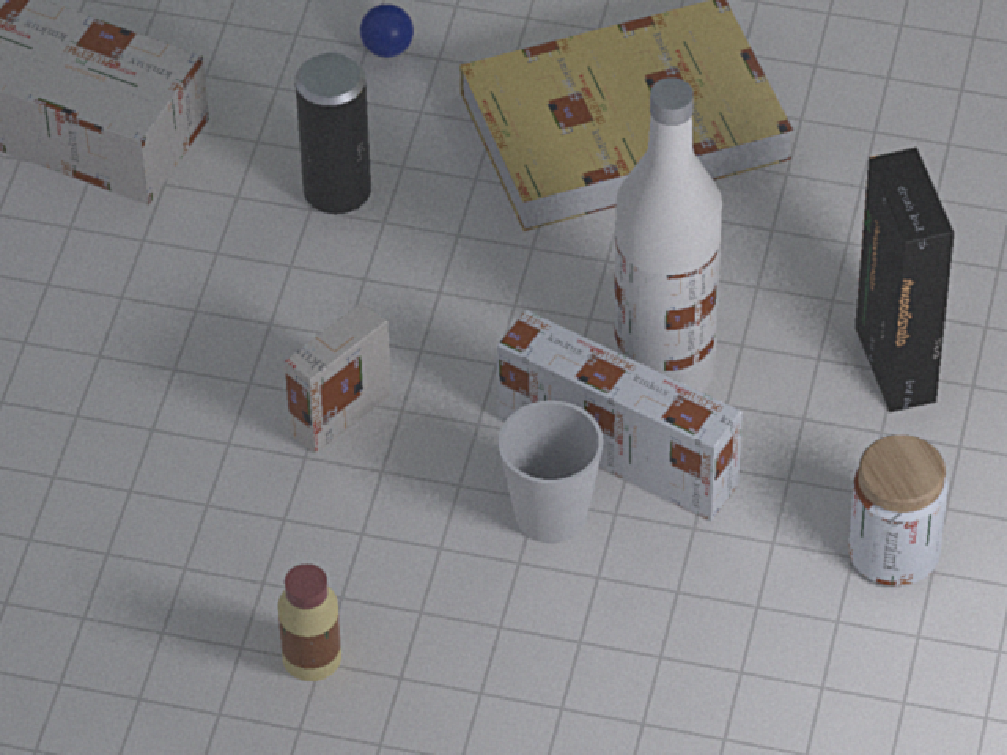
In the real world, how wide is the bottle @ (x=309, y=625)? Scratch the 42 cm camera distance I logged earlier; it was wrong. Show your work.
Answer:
Distance from the camera: about 306.1 cm
Edge pixels: (279, 624), (338, 620)
Span in pixels = sqrt((338 - 279)^2 + (624 - 620)^2) = 59 px
Focal length: about 4390 px
Real span = distance from the camera * span in pixels / focal length = 306.1 * 59 / 4390 = 4.1 cm
